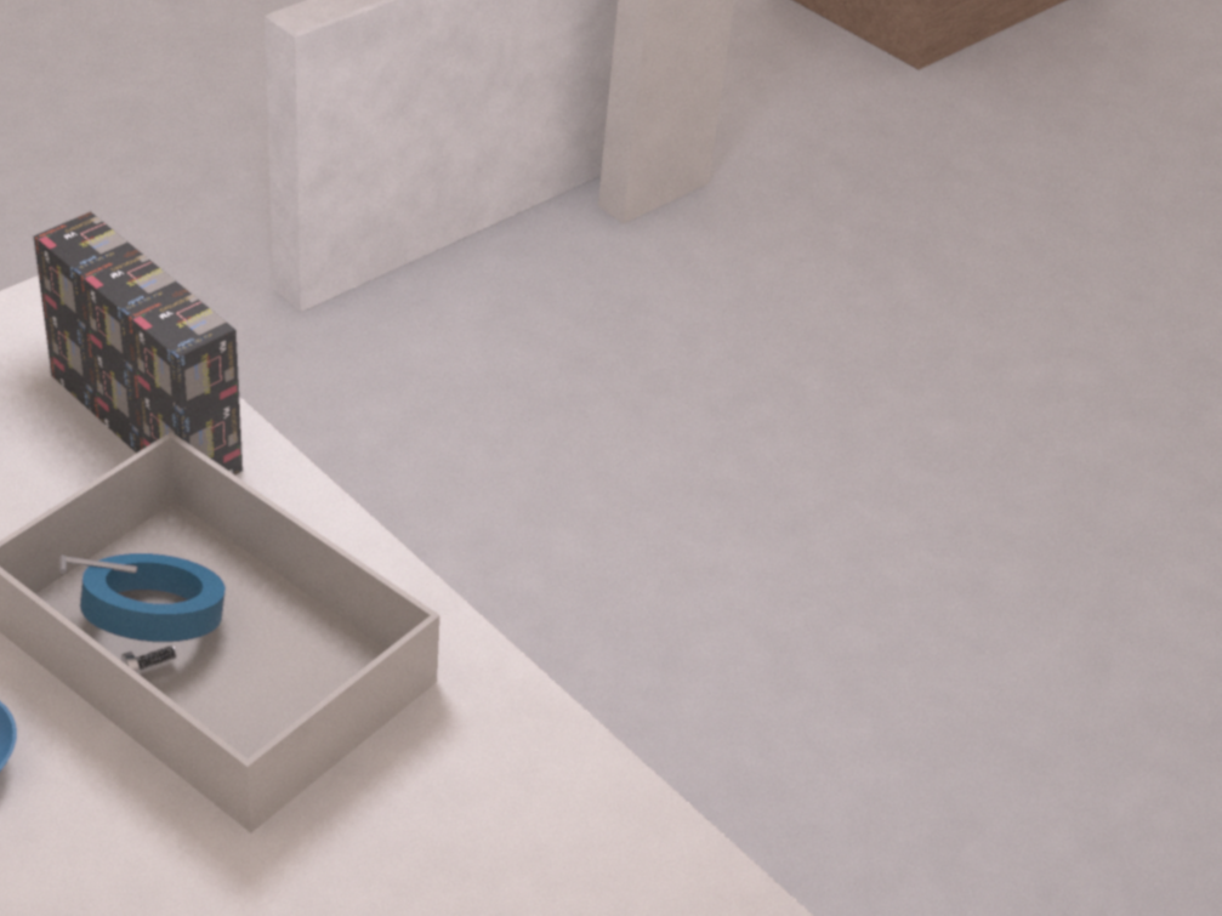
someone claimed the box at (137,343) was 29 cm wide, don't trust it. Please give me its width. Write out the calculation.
Depth: about 171.4 cm
Endpoints: (37, 270), (241, 436)
Apparent size = sqrt((241 - 37)^2 + (436 - 270)^2) = 263 px
Focal length: about 2010 px
Physical size = depth * apparent size / focal length = 171.4 * 263 / 2010 = 22.4 cm
